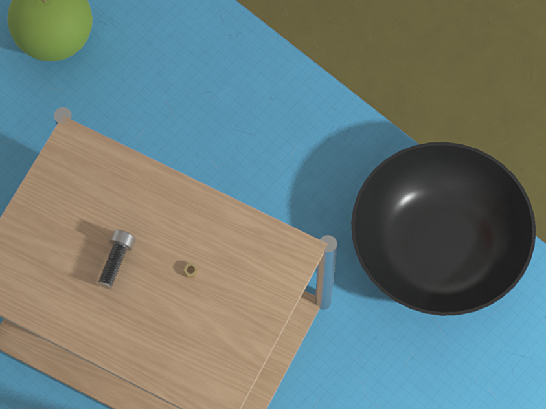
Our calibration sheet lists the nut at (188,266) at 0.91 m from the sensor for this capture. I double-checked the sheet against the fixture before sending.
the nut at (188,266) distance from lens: 0.91 m.
